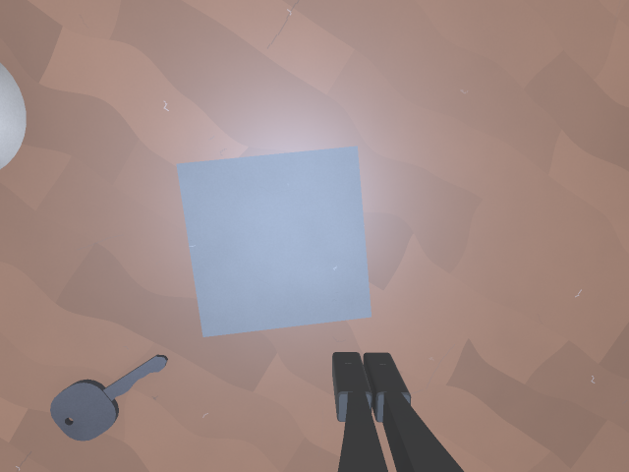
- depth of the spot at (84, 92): 5.9 in
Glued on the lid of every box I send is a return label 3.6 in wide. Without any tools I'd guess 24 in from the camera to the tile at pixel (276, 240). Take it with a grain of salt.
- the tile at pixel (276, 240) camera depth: 6.4 in
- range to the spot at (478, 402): 7.1 in
